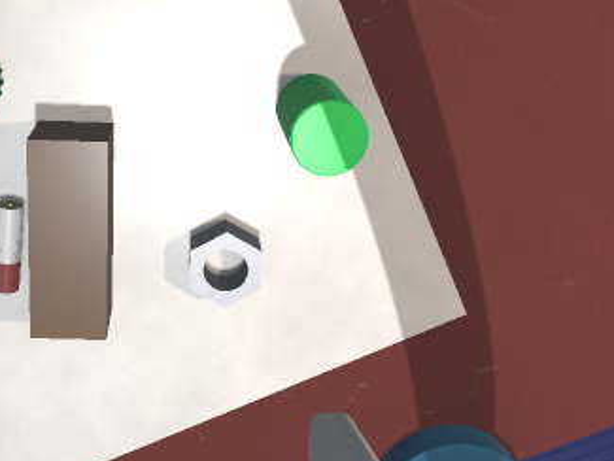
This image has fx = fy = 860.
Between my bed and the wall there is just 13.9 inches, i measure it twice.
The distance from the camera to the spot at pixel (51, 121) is 17.4 inches.
